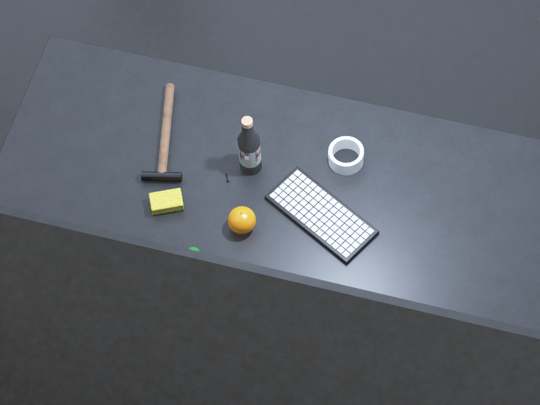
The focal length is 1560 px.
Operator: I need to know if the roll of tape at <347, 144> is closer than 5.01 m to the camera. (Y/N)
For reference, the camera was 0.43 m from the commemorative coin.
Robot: Y.
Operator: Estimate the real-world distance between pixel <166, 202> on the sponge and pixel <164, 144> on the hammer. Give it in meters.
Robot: About 0.19 m.
